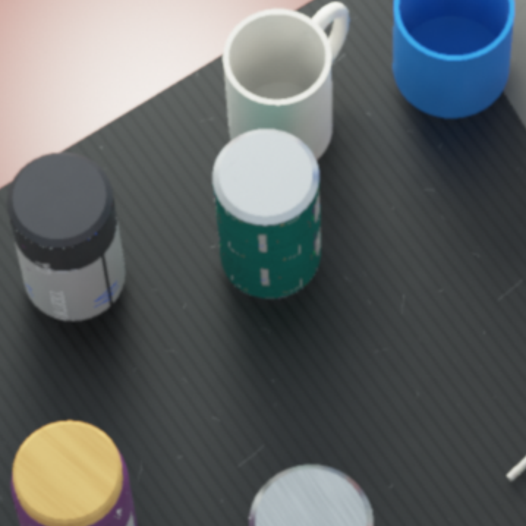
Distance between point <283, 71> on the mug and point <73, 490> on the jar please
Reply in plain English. Taking depth into account, point <283, 71> on the mug and point <73, 490> on the jar are 0.4 m apart.
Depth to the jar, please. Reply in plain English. The camera sees the jar at a depth of 1.9 m.
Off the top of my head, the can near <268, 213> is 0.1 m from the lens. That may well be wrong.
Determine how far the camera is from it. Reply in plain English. The can near <268, 213> is at a depth of 2 m.
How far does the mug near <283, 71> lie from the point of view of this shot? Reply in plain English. Relative to the camera, the mug near <283, 71> sits at a depth of 2.1 m.
